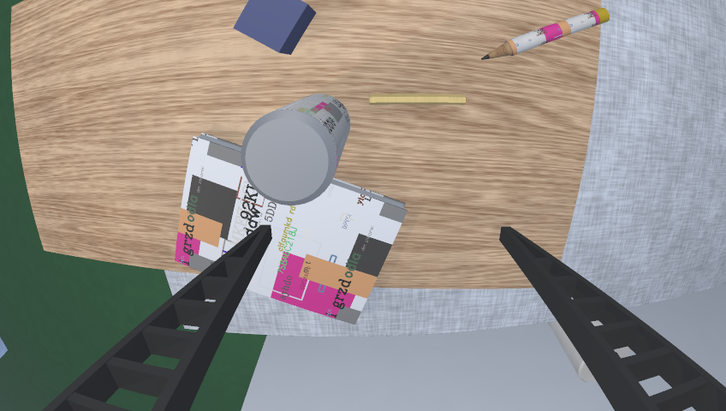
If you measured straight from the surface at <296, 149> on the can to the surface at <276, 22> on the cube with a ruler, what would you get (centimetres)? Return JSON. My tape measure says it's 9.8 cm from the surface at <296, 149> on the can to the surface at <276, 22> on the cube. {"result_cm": 9.8}
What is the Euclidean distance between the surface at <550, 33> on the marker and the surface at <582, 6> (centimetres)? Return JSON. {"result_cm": 4.6}
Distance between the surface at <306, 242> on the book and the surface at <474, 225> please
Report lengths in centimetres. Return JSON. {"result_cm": 12.8}
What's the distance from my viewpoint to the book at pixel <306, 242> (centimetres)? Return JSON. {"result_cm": 25.9}
